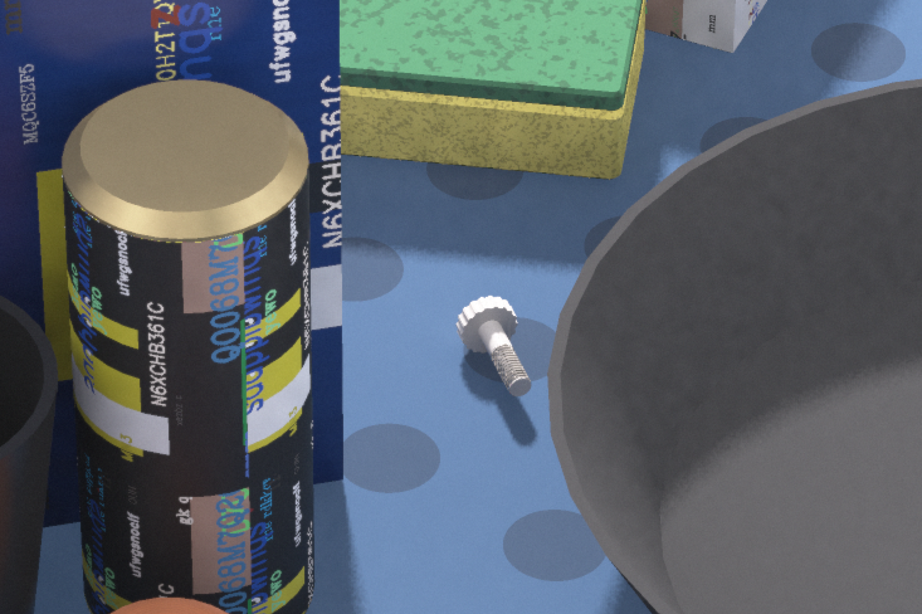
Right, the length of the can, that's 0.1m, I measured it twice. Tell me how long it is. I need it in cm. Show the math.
Actual size = 10.0 cm (your figure)
No estimate is needed, so the answer is 10.0 cm.
